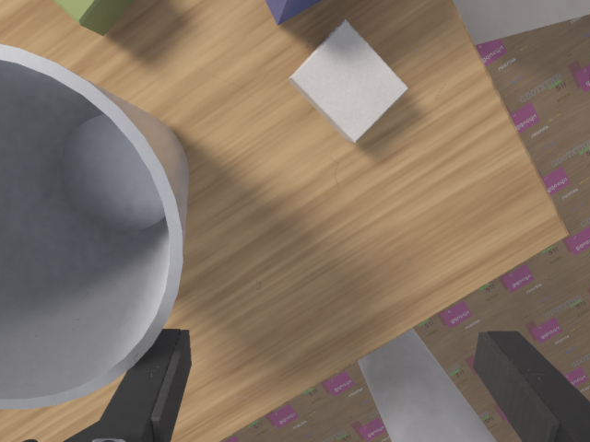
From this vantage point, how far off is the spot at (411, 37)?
200 mm
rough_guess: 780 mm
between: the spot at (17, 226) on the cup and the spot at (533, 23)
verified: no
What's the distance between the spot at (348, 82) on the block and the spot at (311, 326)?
123 mm
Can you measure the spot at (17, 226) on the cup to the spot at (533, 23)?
803 mm
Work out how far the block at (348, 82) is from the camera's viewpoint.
183 mm
